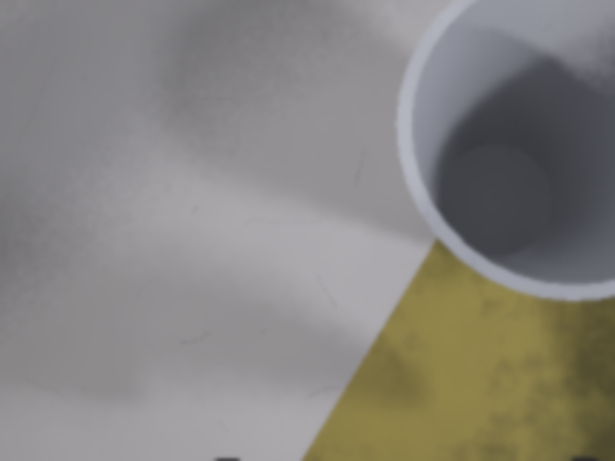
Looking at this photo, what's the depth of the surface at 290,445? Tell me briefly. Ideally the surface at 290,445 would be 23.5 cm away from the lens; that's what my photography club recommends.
22 cm or so.

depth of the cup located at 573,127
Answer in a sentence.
Its depth is about 16.8 cm.

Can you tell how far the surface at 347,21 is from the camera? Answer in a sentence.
Its depth is about 23.1 cm.

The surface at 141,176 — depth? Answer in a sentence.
I'd say 24.1 cm.

